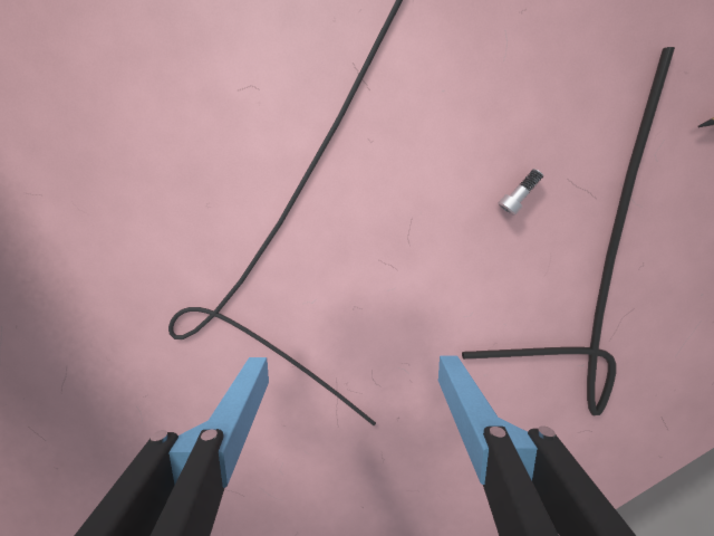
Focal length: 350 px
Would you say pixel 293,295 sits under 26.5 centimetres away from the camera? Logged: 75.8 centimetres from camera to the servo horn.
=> yes
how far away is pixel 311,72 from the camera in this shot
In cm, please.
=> Around 18.7 centimetres.
